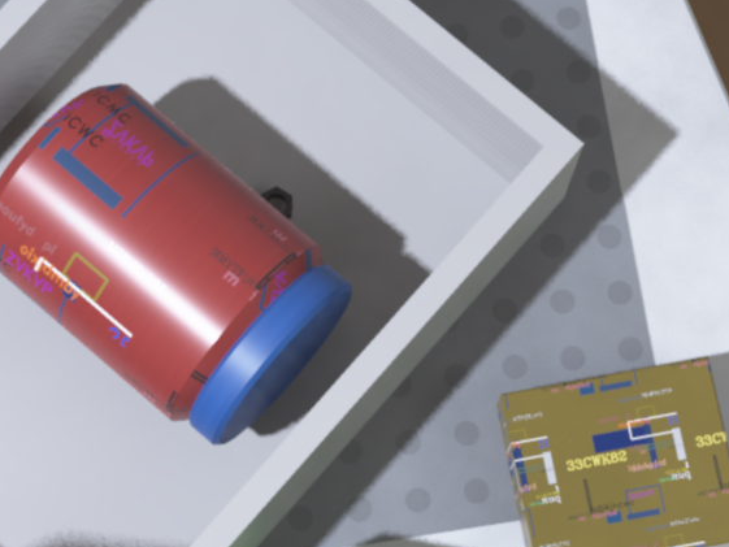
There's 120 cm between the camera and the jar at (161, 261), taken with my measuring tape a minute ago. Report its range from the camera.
120 cm

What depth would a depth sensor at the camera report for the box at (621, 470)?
126.7 cm

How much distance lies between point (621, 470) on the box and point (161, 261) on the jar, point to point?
26.8 cm

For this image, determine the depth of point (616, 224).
133.6 cm

